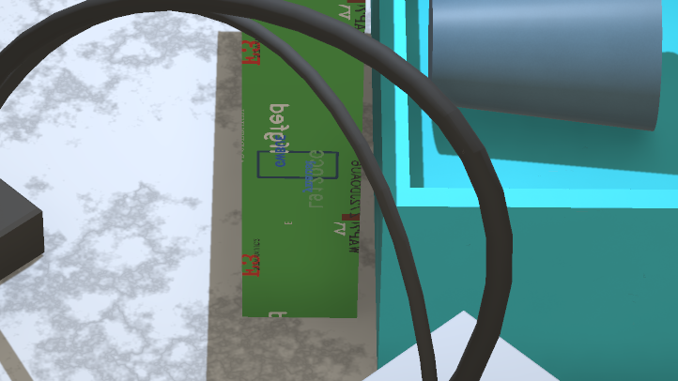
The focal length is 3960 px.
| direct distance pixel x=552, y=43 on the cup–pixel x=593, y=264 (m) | 0.17 |
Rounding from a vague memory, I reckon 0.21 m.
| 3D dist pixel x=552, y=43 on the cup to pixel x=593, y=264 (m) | 0.17 |
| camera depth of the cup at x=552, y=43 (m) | 1.97 |
